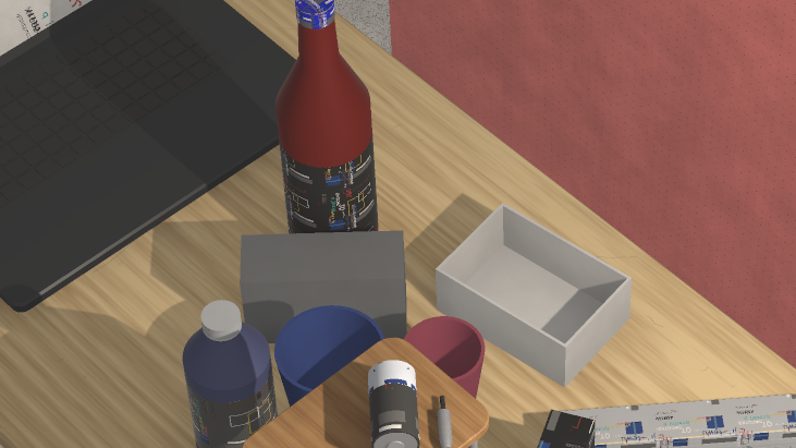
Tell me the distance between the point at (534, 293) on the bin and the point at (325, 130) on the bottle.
Close to 0.25 meters.
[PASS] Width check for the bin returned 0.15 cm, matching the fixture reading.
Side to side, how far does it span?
I think there's been a mix-up: it looks like 0.15 meters, not 0.15 cm.
